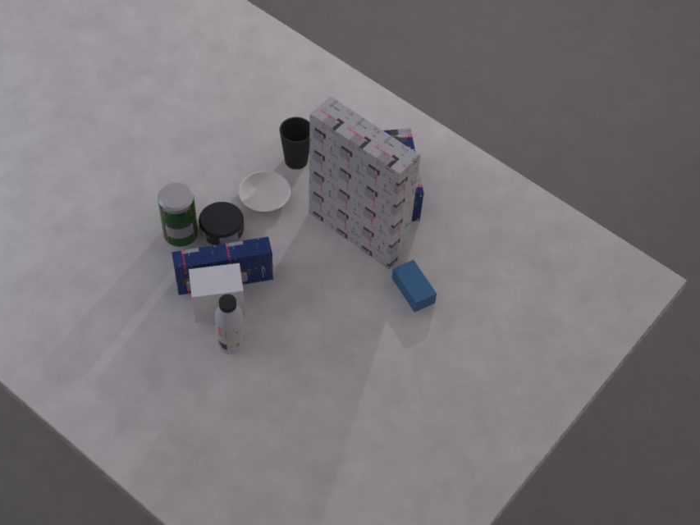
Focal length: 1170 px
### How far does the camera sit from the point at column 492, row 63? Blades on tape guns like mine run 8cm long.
358cm.

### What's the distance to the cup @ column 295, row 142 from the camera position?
225cm.

